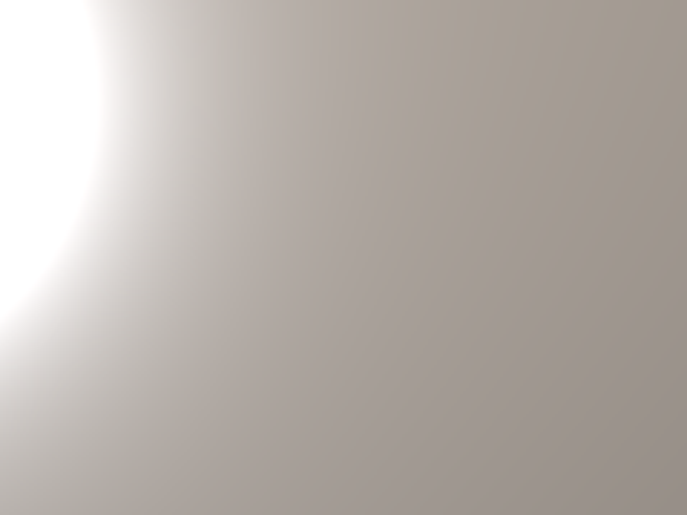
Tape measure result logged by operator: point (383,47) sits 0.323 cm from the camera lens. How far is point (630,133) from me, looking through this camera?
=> 0.372 m.
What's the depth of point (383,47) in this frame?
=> I think there's been a mix-up: it looks like 0.323 m, not 0.323 cm.
